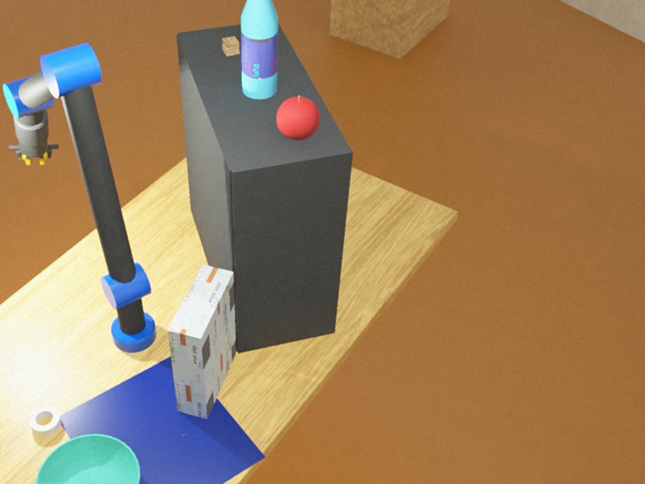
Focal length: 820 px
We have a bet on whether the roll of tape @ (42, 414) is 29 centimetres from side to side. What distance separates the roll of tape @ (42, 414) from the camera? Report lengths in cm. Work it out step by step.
True size ≈ 5.2 cm
Edge pixels: (30, 426), (59, 416)
Size in the image = sqrt((59 - 30)^2 + (426 - 416)^2) = 31 px
Depth = focal length * true size / size in the image = 820 * 5.2 / 31 = 137.5 cm
